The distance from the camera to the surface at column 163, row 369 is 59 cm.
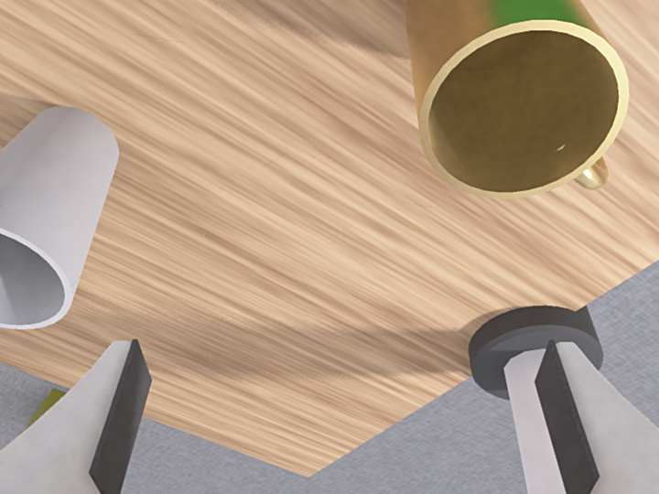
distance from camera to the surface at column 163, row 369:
59 cm
